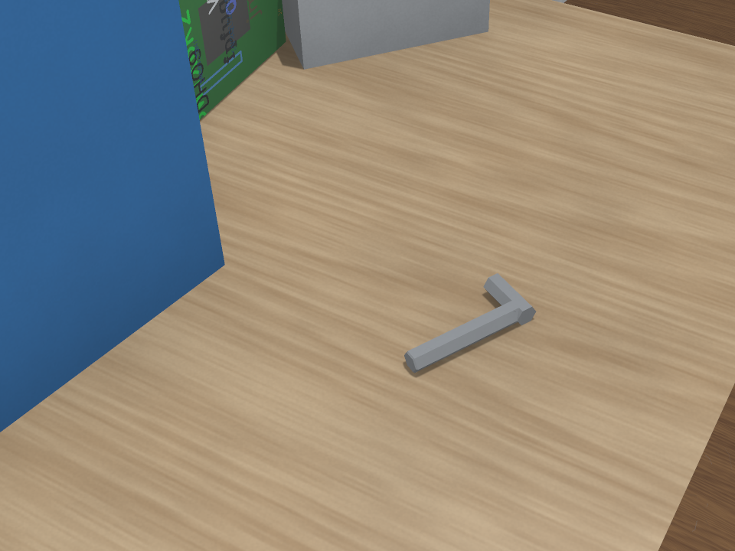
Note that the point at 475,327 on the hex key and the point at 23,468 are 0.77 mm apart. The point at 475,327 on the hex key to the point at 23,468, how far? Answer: I think there's been a mix-up: it looks like 114 mm, not 0.77 mm.
